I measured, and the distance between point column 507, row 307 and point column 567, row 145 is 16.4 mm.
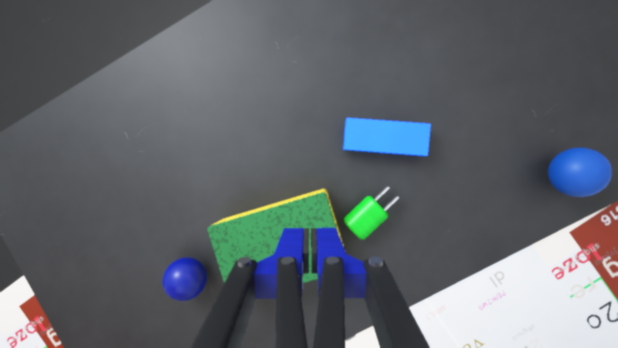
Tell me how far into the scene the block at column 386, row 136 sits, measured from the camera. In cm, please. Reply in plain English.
Somewhere near 29.6 cm.

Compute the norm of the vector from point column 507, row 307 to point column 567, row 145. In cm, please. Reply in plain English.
That 16.4 mm doesn't fit this picture. I'd estimate 16.4 cm.

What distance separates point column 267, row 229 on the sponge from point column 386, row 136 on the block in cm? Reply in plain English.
Somewhere around 13.6 cm.

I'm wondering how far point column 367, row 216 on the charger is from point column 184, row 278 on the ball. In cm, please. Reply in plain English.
roughly 17.6 cm

